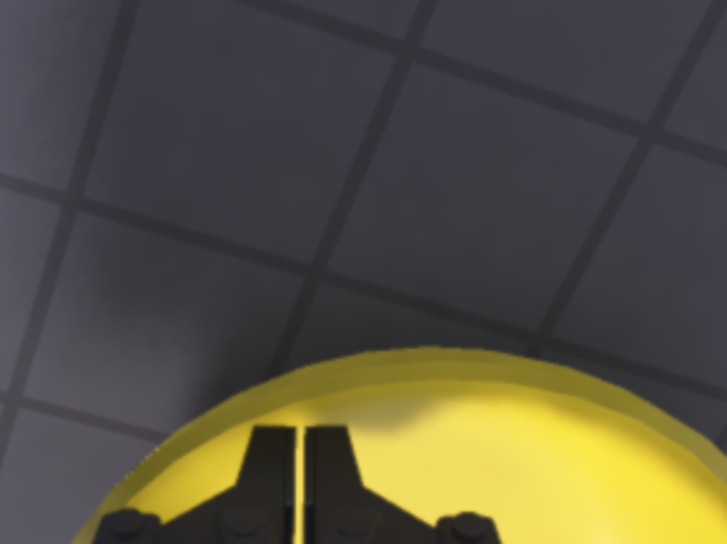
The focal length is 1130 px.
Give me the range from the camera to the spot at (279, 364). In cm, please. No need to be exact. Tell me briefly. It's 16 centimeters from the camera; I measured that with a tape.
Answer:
You said it's 16 centimeters.
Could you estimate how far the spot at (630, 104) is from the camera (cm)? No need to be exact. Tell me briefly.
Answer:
14 centimeters.
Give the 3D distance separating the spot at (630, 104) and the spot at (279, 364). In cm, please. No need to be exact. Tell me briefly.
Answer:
It comes to 6 centimeters.
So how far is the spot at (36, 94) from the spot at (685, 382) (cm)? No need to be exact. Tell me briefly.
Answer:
10 centimeters
